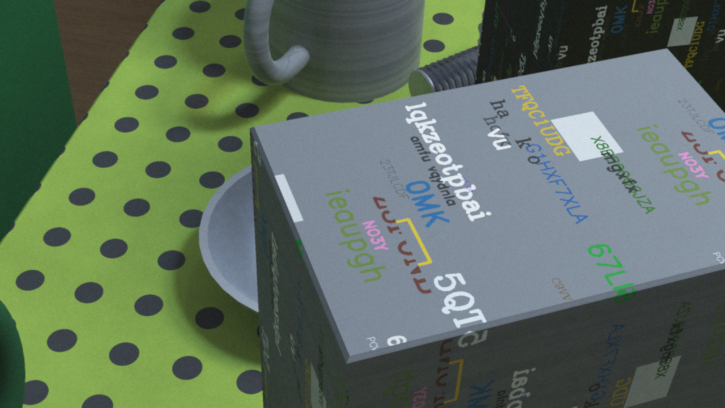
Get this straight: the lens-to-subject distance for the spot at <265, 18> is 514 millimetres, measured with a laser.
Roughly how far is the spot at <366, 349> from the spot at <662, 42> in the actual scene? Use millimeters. It comes to 220 millimetres.
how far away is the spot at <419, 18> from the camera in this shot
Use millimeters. 580 millimetres.
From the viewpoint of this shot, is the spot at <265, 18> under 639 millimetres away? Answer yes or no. yes
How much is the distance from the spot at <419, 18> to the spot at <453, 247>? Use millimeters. It comes to 349 millimetres.
